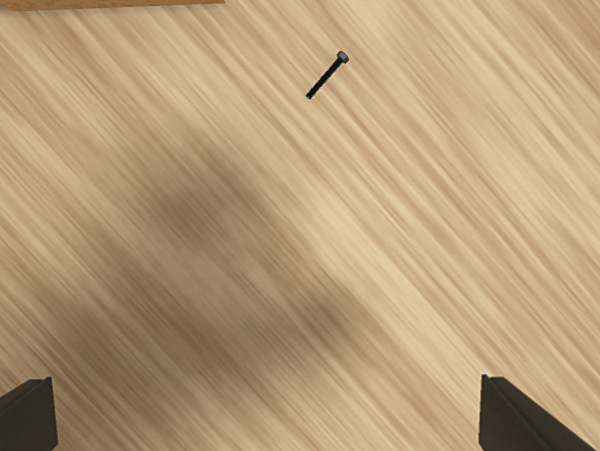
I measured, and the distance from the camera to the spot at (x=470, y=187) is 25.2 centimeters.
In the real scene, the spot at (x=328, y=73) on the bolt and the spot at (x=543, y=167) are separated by 13.6 centimeters, point to point.
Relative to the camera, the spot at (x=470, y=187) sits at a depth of 25.2 centimeters.
